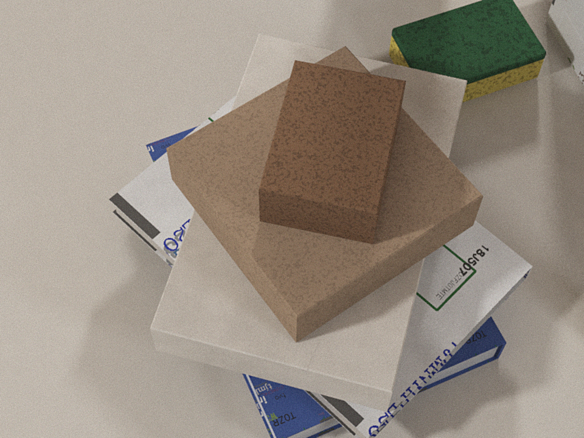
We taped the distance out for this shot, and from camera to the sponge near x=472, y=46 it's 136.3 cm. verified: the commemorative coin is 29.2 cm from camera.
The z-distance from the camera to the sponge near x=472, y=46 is 136.3 cm.
